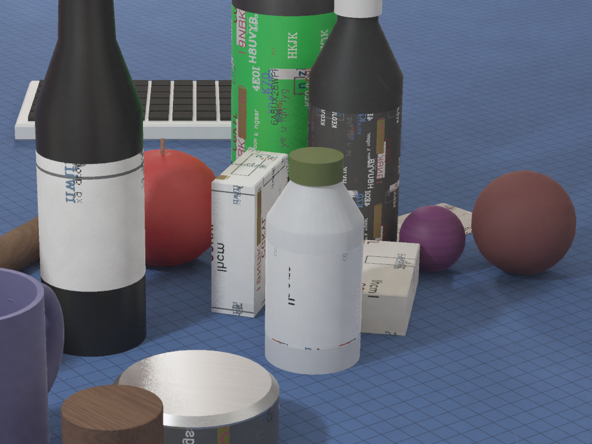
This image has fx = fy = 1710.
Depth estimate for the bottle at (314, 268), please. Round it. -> approximately 37 in
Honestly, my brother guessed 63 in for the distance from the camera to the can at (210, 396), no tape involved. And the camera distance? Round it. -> approximately 33 in
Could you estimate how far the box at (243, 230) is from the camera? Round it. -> approximately 40 in
